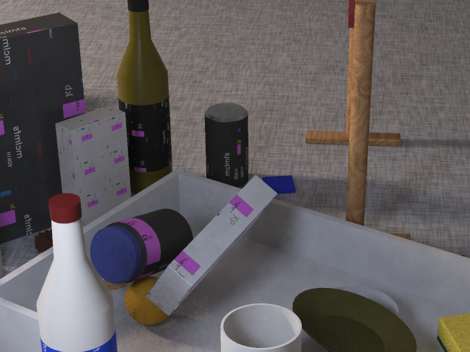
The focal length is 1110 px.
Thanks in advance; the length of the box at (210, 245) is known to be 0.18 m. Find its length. 0.18 m
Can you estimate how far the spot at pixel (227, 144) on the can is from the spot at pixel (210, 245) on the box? 0.32 m
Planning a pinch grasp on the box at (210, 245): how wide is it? 0.03 m
